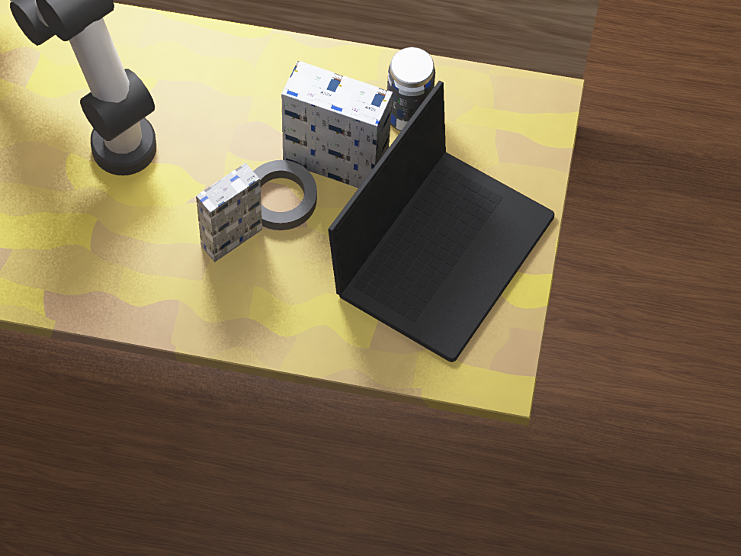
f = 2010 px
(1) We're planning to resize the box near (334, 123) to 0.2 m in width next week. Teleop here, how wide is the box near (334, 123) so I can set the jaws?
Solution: 0.18 m
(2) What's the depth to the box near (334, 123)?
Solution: 3.07 m
